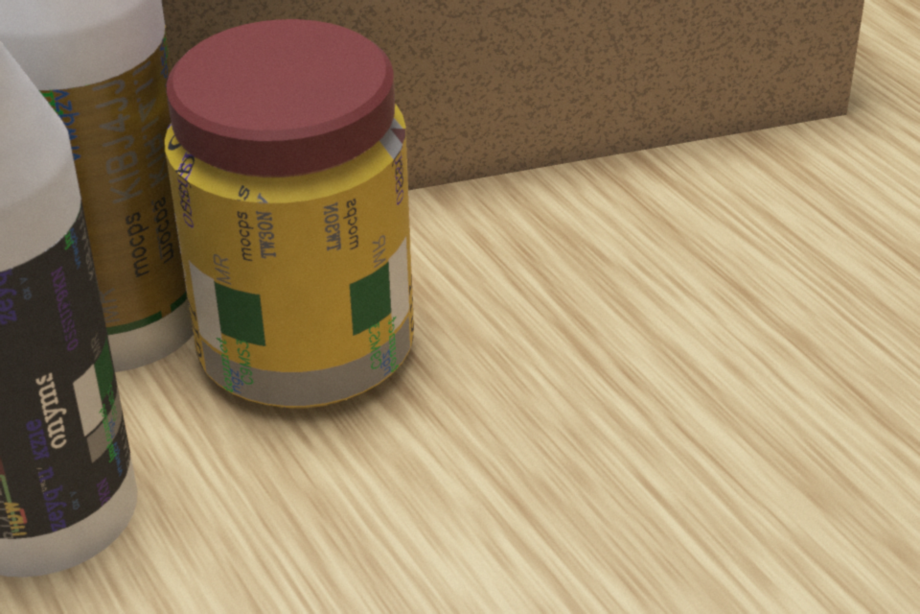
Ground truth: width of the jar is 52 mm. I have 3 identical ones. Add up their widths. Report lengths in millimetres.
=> 156 mm
